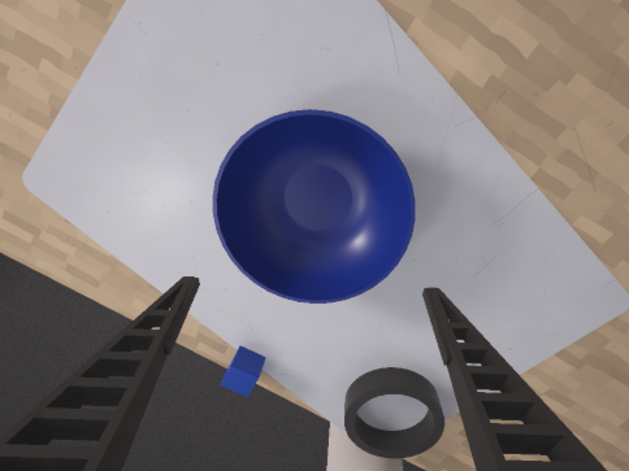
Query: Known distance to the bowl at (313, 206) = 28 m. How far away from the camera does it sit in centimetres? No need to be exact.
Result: 28 m can't be right. It looks like about 28 centimeters.
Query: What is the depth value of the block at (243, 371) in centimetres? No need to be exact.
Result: Approximately 32 centimeters.
